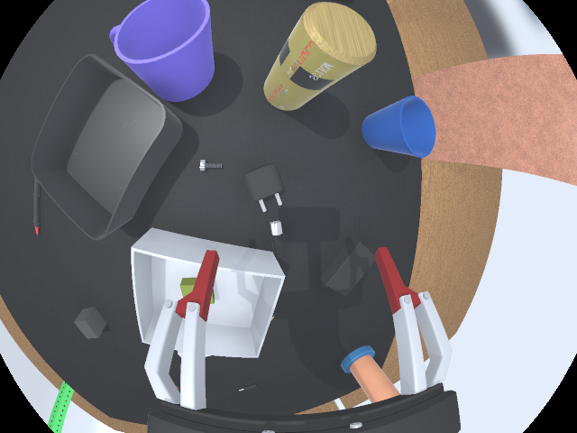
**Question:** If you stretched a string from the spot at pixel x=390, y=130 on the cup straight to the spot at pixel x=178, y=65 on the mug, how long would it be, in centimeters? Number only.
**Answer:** 21.1

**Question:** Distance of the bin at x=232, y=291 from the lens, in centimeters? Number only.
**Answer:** 24.3

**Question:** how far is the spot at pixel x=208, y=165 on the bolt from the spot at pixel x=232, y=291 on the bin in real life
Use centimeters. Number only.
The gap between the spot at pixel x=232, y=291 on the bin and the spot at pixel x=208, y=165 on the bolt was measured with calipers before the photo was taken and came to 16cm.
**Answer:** 16

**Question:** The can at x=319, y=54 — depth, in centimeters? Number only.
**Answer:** 8.6

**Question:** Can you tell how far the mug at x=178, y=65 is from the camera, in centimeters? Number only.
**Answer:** 10

